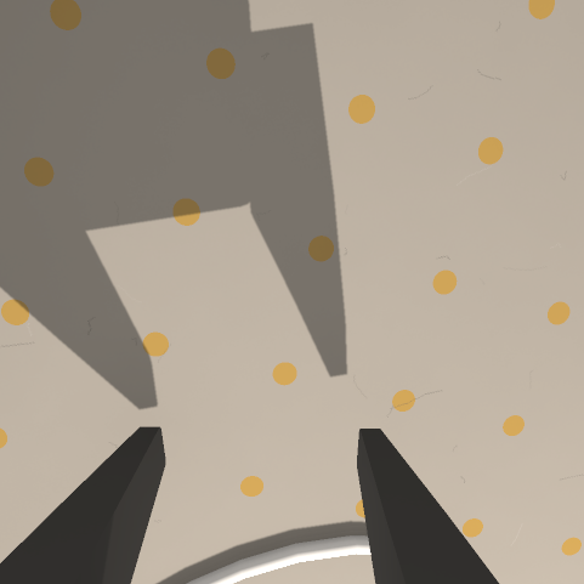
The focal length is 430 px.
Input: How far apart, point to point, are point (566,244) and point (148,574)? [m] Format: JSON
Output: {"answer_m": 0.2}
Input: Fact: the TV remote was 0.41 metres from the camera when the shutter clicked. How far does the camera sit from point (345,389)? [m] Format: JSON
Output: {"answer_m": 0.16}
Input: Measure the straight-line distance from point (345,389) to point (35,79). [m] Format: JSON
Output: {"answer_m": 0.15}
